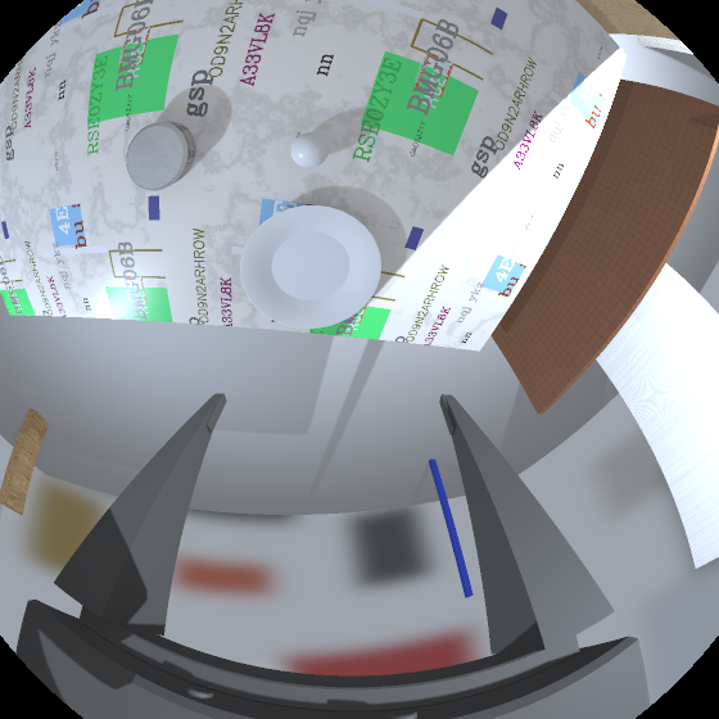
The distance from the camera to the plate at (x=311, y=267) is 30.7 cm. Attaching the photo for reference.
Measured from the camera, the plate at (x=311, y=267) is 30.7 cm away.
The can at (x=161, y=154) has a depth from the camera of 15.9 cm.
